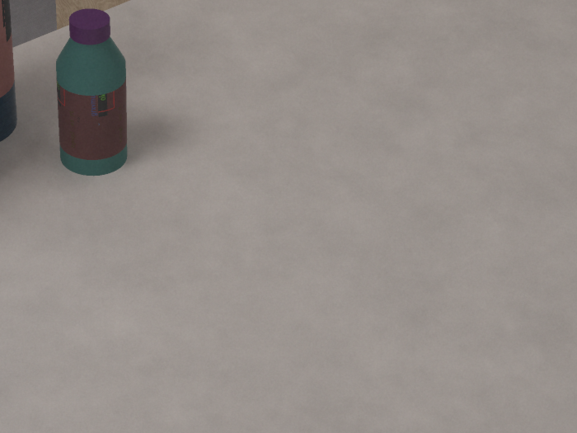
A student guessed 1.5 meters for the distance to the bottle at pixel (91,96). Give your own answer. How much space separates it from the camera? 1.21 meters.
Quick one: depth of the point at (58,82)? 1.22 meters.
